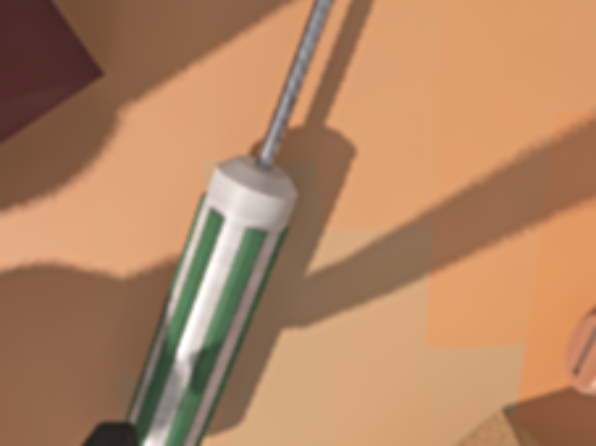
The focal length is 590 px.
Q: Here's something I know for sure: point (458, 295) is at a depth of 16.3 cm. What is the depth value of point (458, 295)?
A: 16.3 cm
